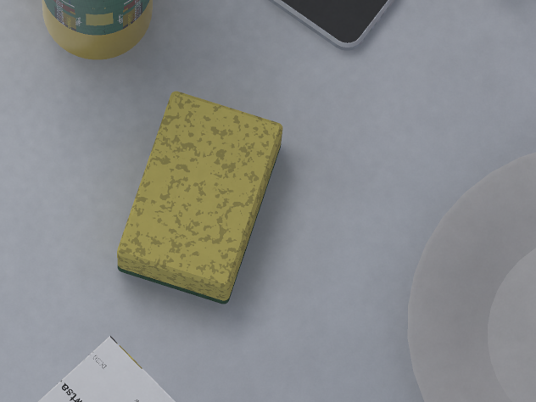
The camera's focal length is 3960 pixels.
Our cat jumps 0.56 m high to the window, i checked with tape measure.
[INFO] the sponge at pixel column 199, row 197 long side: 0.1 m
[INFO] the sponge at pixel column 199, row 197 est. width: 0.06 m
